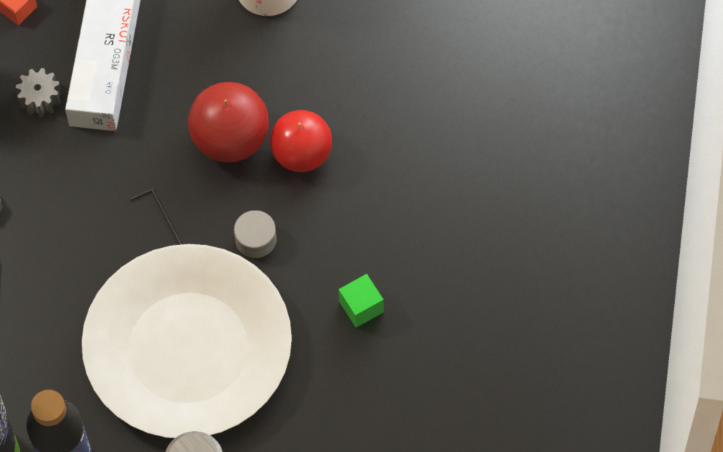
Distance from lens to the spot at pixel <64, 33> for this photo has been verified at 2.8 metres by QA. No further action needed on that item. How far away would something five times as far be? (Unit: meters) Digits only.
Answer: 14
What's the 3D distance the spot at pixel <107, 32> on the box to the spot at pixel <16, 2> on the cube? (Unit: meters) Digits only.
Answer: 0.1
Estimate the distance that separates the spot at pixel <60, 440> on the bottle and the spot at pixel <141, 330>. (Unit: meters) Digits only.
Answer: 0.2
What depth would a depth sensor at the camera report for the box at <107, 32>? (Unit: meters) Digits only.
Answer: 2.76
